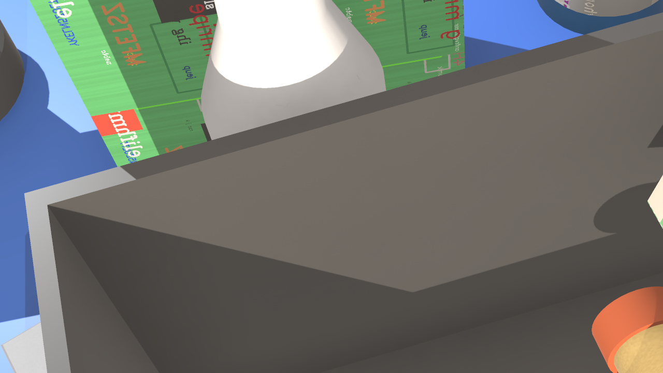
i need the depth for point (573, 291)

450mm.

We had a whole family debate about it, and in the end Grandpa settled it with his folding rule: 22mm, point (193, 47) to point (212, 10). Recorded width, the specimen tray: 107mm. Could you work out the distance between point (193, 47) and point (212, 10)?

22mm.

